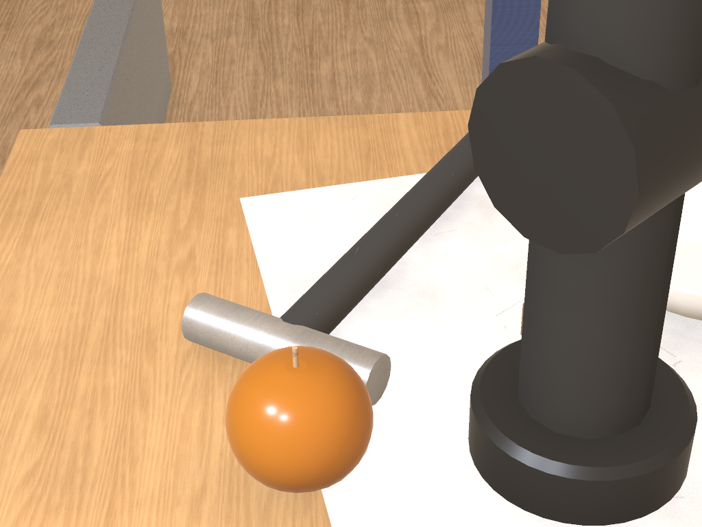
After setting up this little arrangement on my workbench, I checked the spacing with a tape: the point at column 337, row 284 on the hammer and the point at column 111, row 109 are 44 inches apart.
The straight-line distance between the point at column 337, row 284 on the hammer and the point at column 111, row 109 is 44 inches.
